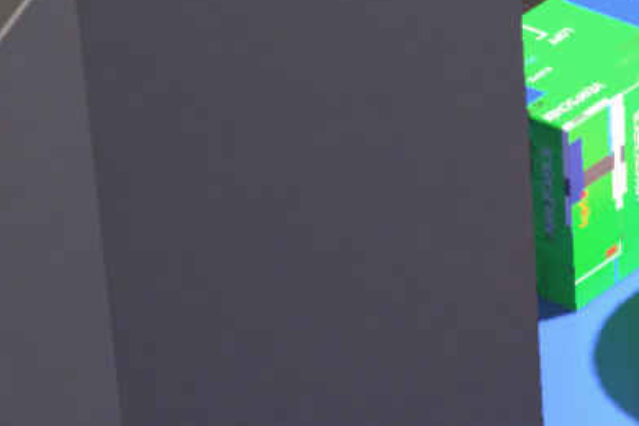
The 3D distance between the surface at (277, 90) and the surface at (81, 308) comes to 0.12 m.
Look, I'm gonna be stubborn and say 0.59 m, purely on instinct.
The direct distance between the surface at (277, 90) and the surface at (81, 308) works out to 0.12 m.
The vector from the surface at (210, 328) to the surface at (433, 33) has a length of 0.13 m.
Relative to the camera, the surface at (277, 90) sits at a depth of 1.39 m.
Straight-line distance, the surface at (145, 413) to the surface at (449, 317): 0.16 m.
